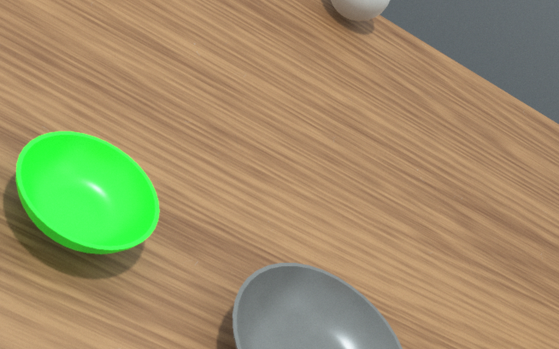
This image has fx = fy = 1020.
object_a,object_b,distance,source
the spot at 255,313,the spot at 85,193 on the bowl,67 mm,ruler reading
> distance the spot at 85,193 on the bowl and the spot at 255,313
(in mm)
67 mm
